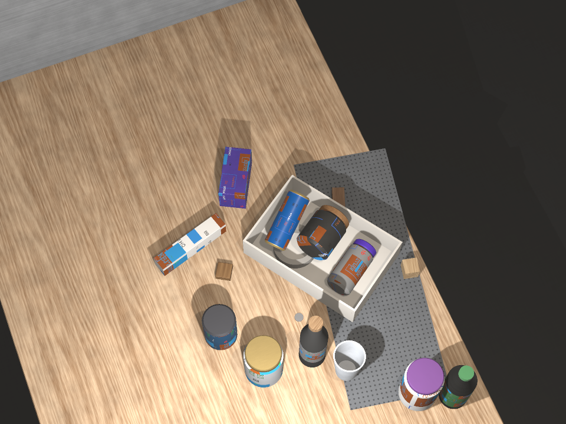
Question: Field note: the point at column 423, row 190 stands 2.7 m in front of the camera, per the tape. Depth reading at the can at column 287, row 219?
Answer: 2.03 m

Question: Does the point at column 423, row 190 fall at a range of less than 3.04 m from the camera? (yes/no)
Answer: Yes

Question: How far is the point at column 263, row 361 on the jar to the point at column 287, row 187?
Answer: 0.37 m

